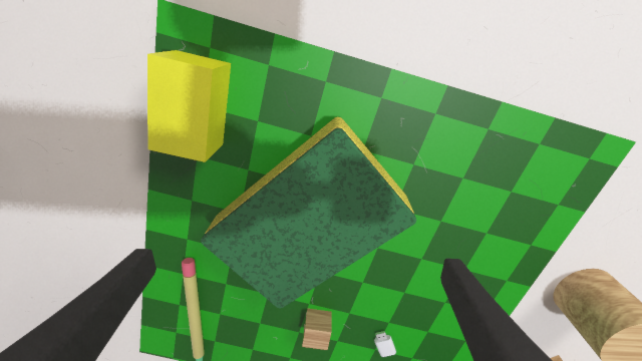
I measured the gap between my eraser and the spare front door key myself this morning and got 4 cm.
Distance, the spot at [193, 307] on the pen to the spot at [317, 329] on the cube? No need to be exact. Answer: 10 cm
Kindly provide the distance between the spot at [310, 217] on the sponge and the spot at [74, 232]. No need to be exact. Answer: 19 cm
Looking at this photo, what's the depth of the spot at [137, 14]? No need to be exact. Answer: 18 cm
